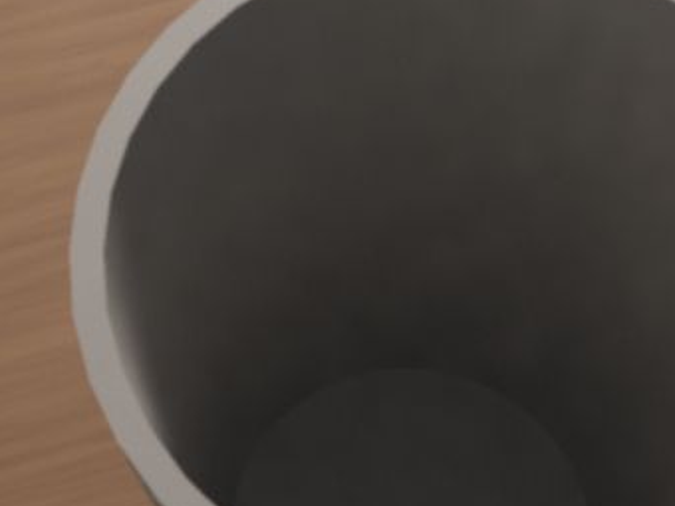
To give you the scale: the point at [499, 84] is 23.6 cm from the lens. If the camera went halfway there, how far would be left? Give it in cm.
It works out to 11.8 cm.
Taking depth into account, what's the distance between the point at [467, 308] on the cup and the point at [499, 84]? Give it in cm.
4.5 cm
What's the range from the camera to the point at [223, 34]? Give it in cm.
The camera is 21.4 cm from the point at [223, 34].
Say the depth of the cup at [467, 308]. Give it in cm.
27.5 cm.
